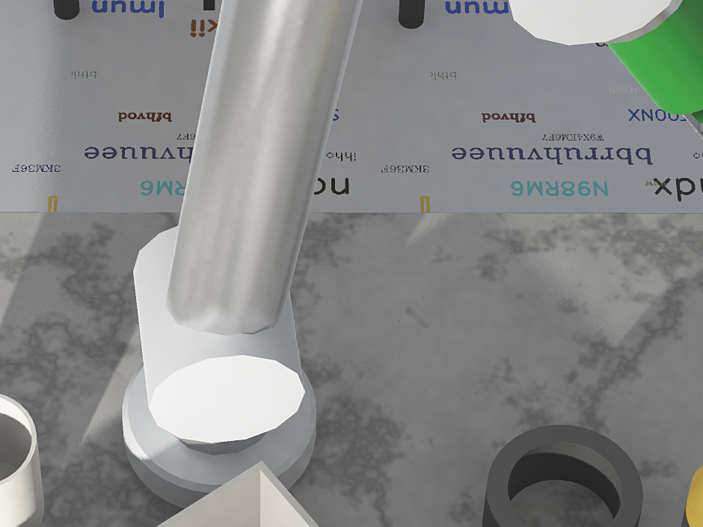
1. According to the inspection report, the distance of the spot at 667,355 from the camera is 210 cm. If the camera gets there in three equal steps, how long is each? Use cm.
70 cm
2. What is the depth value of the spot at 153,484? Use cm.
201 cm
